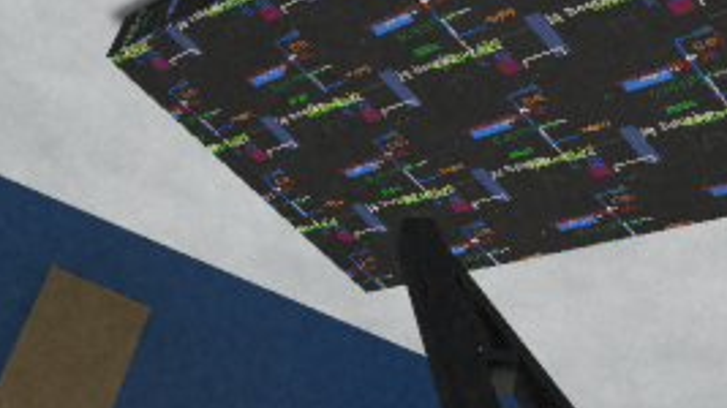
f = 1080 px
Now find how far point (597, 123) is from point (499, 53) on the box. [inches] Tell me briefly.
Going straight from point (499, 53) on the box to point (597, 123) covers 1.8 in.
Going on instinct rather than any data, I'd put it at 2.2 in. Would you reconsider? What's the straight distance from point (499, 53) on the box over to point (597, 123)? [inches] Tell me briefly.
As the crow flies, point (499, 53) on the box to point (597, 123) is 1.8 in.
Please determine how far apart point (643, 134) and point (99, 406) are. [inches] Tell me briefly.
The vector from point (643, 134) to point (99, 406) has a length of 76.7 in.
